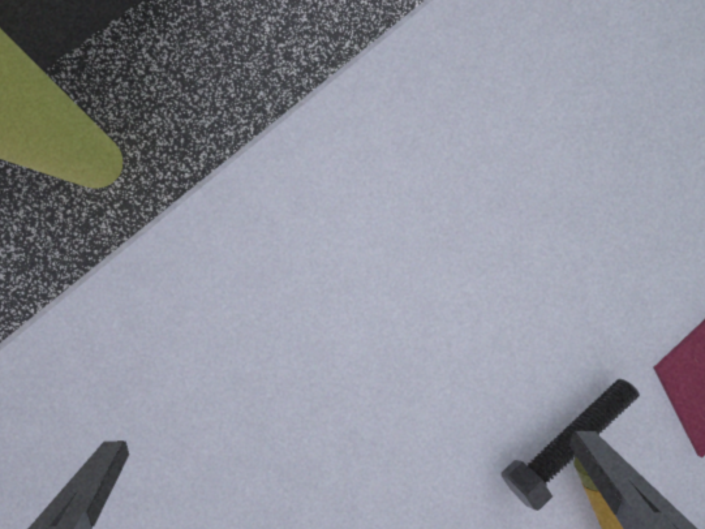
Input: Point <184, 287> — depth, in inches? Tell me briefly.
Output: Seen from the camera, point <184, 287> lies at a depth of 6.6 inches.
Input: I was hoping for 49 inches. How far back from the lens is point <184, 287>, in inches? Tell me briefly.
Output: The z-distance from the camera to point <184, 287> is 6.6 inches.
